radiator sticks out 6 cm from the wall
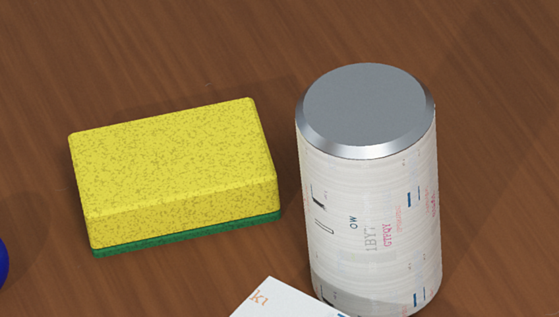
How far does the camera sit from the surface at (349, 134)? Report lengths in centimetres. Roughly 105.5 cm from the viewpoint.
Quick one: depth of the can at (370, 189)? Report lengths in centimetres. About 106.2 cm.
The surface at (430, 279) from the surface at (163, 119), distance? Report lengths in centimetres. The distance is about 17.8 cm.
